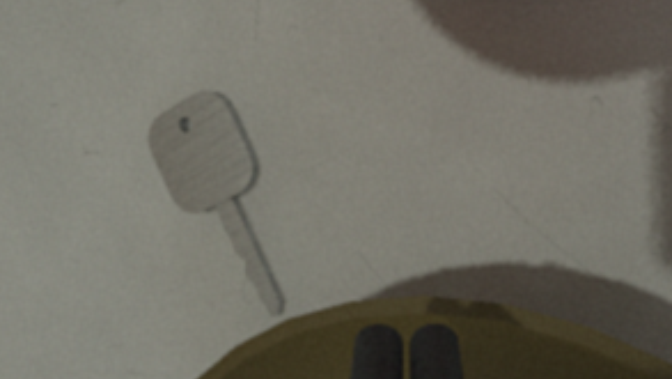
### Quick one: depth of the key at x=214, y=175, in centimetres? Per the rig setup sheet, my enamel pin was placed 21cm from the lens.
16.1

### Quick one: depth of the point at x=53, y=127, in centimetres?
18.8

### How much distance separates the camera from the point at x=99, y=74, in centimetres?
17.7

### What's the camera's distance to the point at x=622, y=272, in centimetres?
12

